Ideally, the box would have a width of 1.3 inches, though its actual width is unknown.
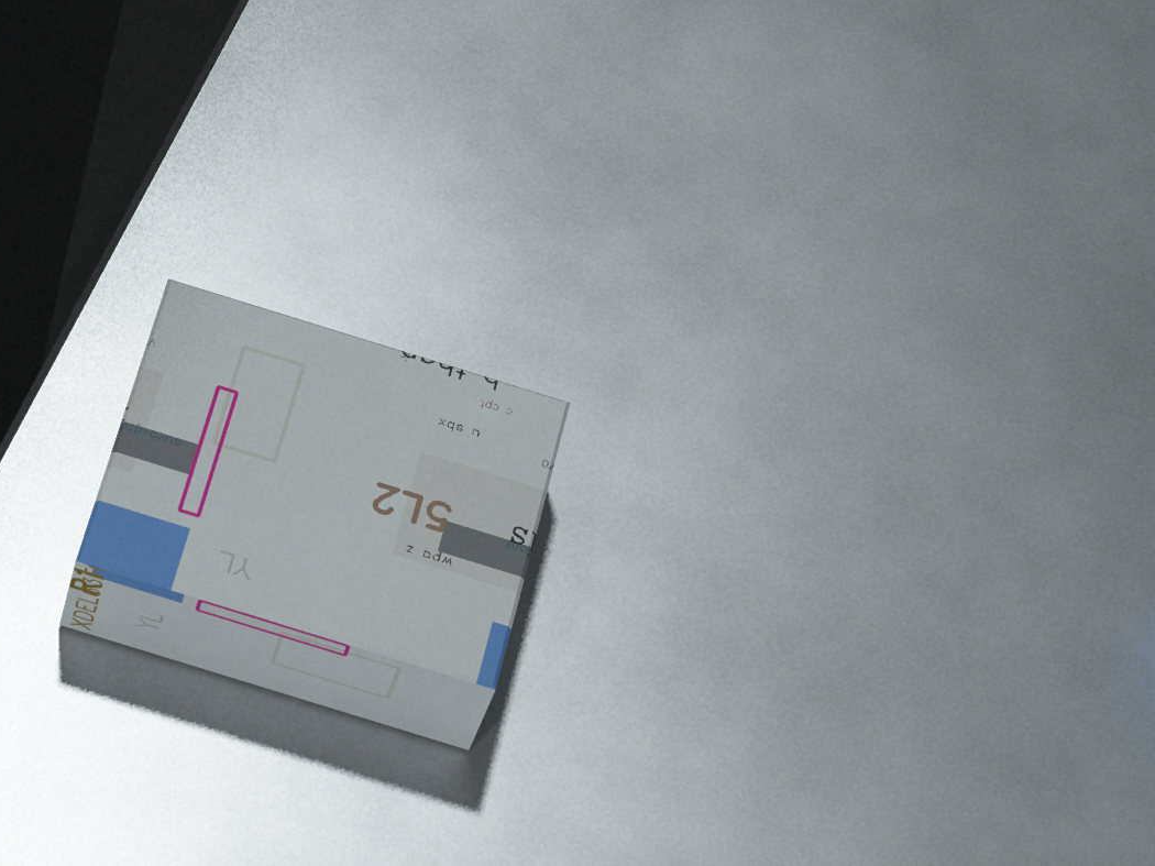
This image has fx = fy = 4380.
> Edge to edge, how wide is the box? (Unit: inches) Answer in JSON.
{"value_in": 3.2}
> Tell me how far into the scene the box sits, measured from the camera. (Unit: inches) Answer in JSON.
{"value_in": 33}
